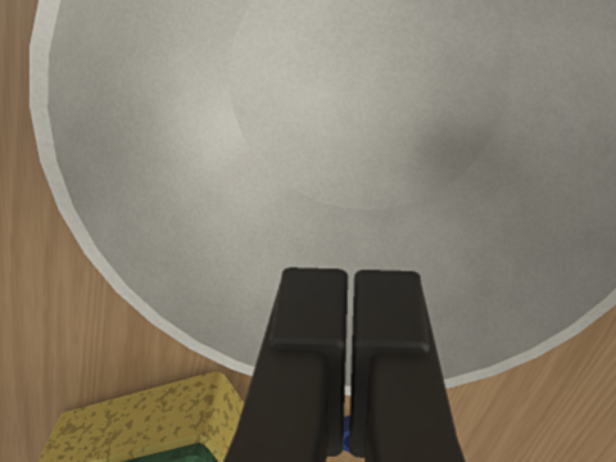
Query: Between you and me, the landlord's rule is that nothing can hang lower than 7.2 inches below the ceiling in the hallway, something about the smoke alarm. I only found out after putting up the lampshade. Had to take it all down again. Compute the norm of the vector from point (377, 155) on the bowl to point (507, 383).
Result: 3.8 inches
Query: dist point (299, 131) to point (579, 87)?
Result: 2.5 inches
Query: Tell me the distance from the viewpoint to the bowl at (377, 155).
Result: 5.9 inches
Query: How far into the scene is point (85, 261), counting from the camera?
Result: 7 inches
